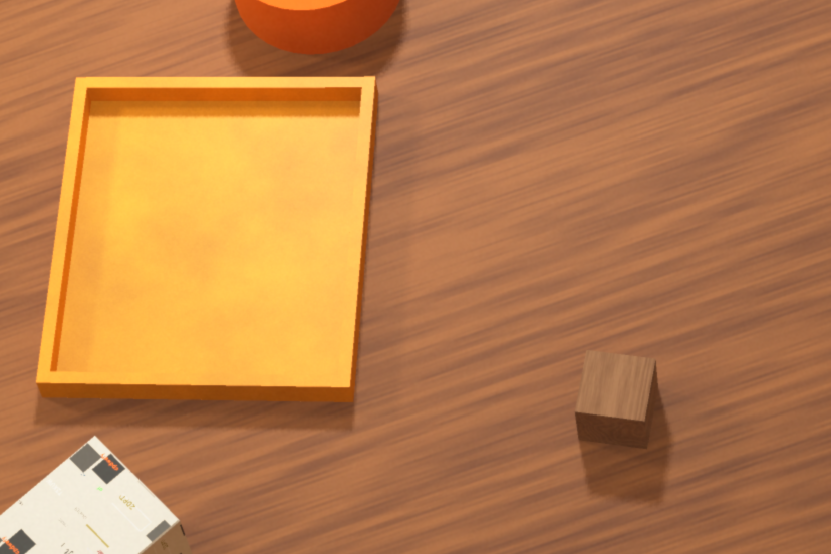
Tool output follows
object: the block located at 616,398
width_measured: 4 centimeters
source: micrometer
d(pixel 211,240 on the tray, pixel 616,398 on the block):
26 centimeters
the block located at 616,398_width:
4 centimeters
